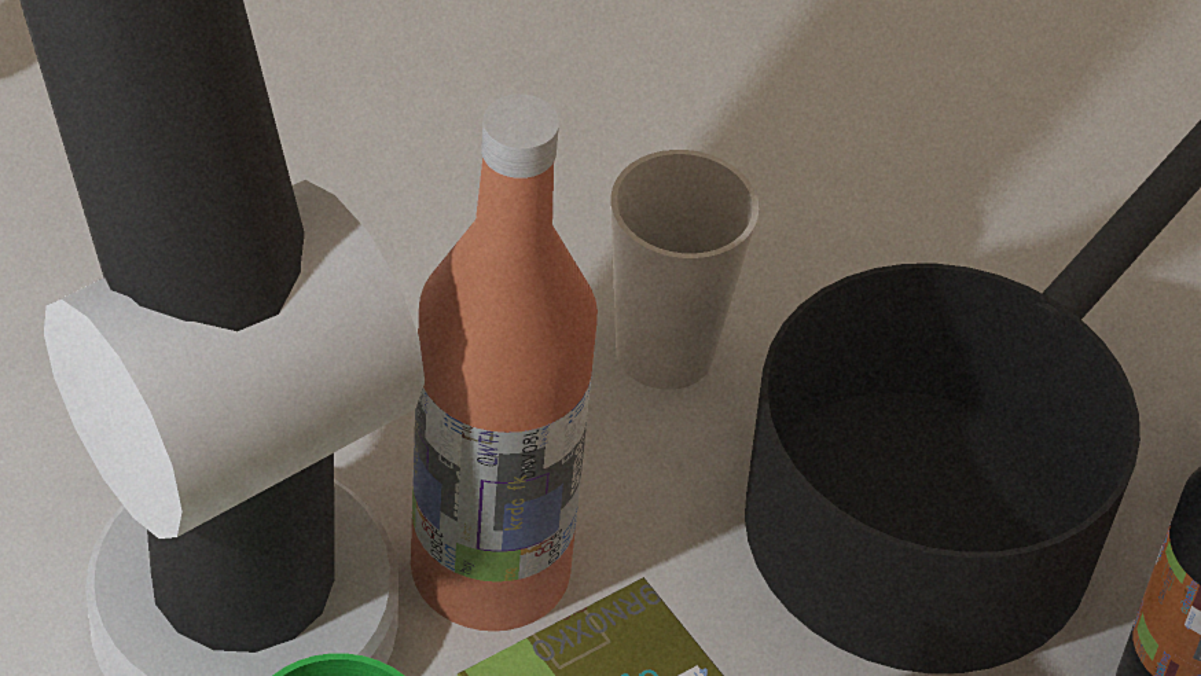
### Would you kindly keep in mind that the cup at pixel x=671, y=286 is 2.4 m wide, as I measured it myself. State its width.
Roughly 2.4 in. The 2.4 m figure must have the wrong number or unit.

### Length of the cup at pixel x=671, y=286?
4.8 in

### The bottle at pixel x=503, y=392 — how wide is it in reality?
2.8 in

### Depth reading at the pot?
54 in

